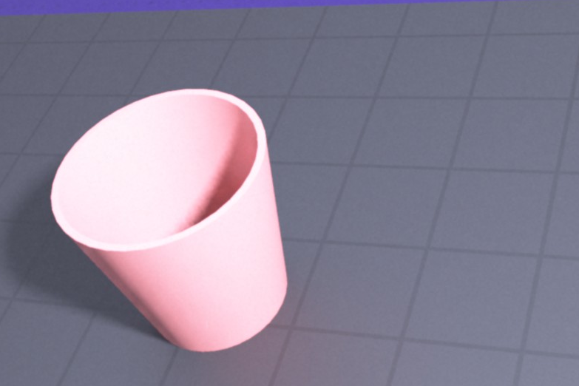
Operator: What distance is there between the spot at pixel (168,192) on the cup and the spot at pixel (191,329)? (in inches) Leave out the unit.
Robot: 2.7
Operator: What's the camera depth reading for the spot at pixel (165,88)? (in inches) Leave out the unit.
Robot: 23.5
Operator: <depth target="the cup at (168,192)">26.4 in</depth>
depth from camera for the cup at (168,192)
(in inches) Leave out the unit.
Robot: 26.4
